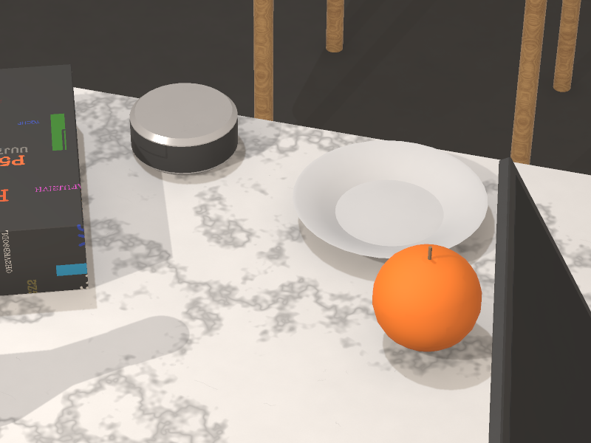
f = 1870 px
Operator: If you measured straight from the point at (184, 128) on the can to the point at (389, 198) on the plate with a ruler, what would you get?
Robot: 16.8 centimetres
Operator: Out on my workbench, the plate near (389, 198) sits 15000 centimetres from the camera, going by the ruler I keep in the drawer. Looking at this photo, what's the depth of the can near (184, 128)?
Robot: 144.8 centimetres
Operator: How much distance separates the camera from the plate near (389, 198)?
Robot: It looks closer to 143.1 centimetres, so I'd double-check that 15000 centimetres.
